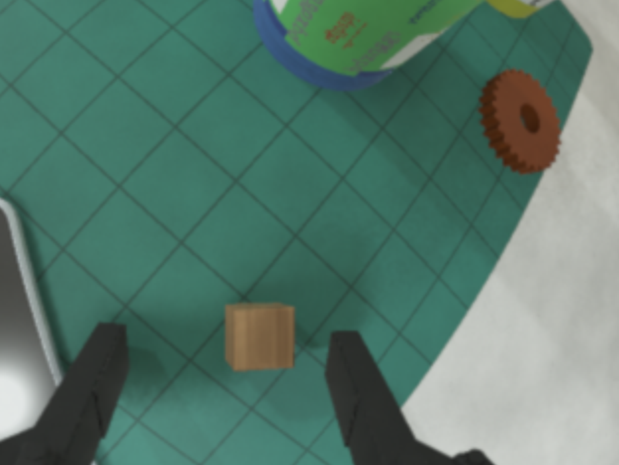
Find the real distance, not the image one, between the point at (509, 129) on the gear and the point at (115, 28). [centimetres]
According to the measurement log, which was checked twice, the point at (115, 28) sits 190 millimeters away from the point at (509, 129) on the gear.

It's 19 centimeters, as stated.

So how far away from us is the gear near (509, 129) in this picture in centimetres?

20.7 centimeters from the camera.

